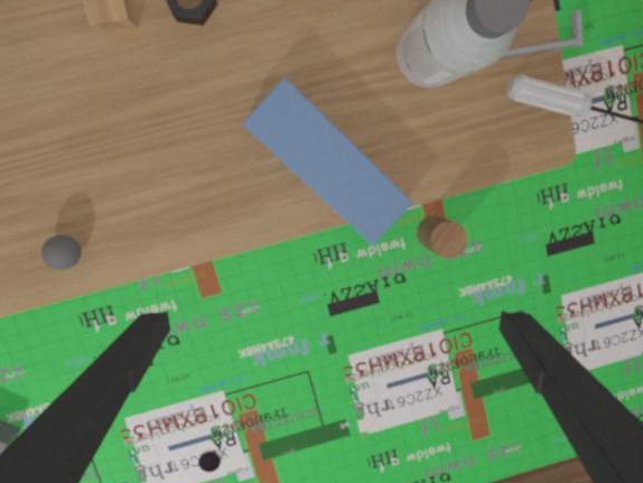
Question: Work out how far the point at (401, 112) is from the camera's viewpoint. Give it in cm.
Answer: about 37.7 cm

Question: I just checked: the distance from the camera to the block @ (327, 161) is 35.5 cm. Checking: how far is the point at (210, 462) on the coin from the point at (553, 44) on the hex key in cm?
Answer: about 43.4 cm

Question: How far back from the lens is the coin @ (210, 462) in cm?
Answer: about 40.8 cm

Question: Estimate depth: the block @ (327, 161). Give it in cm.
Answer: 35.5 cm

